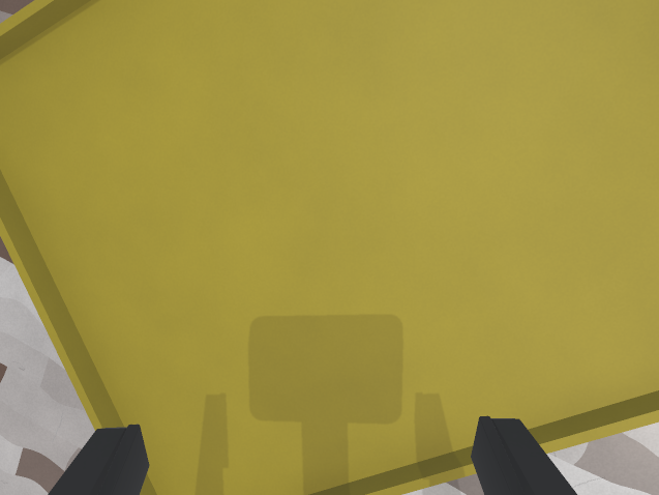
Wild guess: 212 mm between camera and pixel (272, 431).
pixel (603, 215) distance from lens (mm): 136
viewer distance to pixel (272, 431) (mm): 166
